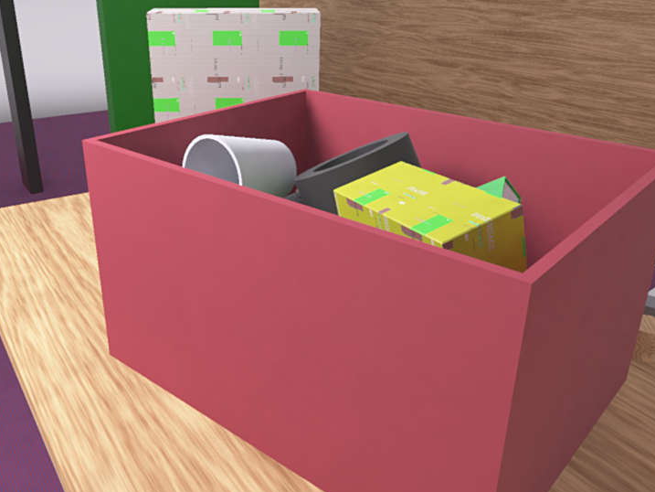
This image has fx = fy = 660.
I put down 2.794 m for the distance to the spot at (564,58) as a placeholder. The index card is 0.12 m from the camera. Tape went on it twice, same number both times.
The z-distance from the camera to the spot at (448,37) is 4.416 m.
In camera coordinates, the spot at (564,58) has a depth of 3.876 m.
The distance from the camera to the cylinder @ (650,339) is 0.665 m.
